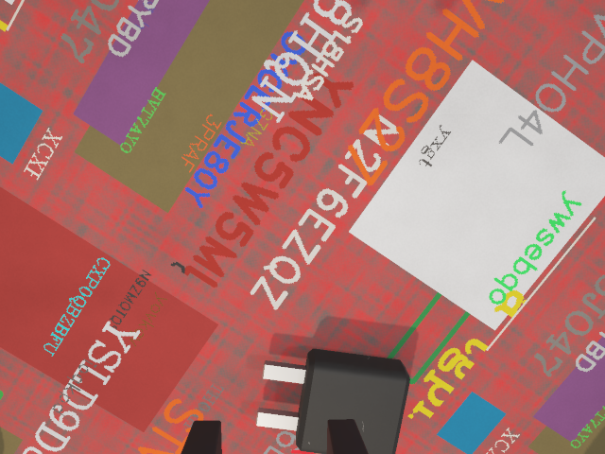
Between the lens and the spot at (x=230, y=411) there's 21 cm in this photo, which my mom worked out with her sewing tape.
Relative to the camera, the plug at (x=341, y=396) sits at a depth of 19 cm.
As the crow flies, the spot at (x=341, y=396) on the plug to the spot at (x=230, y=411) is 5 cm.
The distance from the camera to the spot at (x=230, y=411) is 21 cm.
